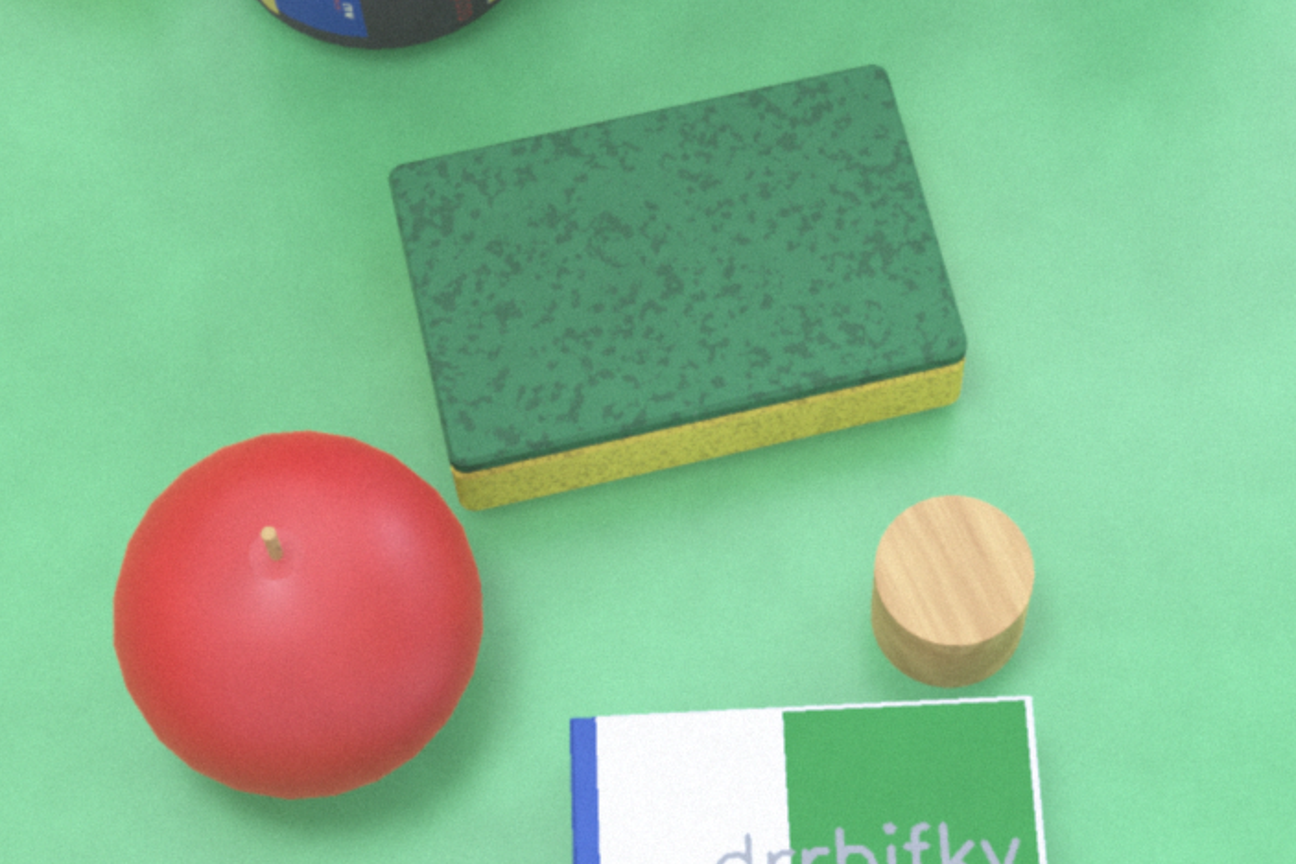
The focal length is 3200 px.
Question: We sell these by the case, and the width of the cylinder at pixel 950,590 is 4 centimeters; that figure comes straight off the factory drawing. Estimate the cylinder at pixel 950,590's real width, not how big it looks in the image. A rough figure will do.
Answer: 4 centimeters.

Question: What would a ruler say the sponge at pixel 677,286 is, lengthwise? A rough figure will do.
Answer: 14 centimeters.

